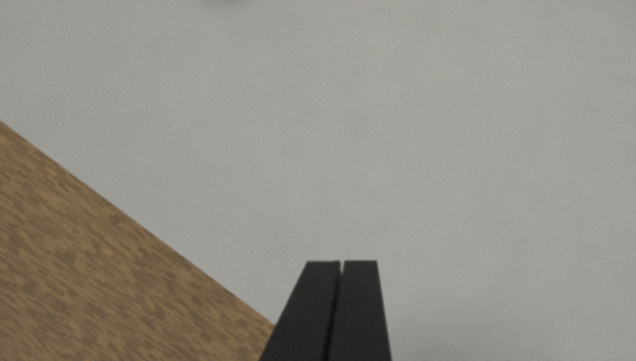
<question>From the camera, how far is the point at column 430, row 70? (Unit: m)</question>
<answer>around 0.233 m</answer>
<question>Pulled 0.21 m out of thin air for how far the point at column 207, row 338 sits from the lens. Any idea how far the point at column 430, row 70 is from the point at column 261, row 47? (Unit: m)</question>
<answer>around 0.073 m</answer>
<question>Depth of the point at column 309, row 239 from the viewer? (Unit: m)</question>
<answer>around 0.285 m</answer>
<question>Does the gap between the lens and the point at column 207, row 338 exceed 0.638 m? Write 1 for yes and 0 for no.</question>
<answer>1</answer>
